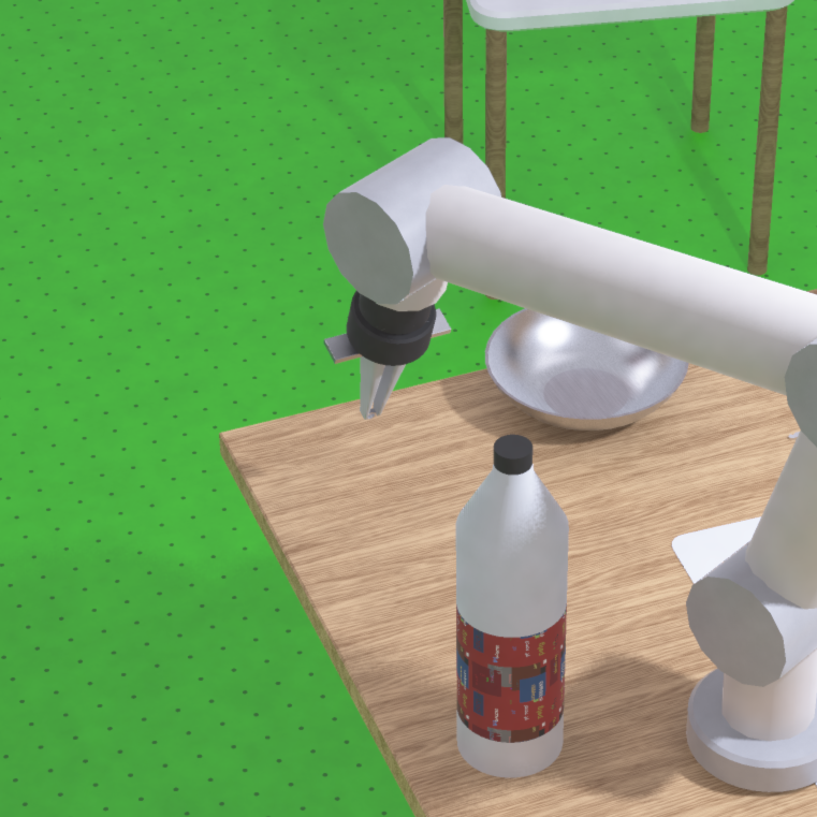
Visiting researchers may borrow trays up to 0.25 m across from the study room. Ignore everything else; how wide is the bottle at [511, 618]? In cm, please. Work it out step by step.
Distance ≈ 230.1 cm
Edges: (456, 606), (566, 606)
Span in the image = 566 − 456 = 110 px
Focal length ≈ 2930 px
Real span = distance × span in the image / focal length = 230.1 × 110 / 2930 = 8.6 cm
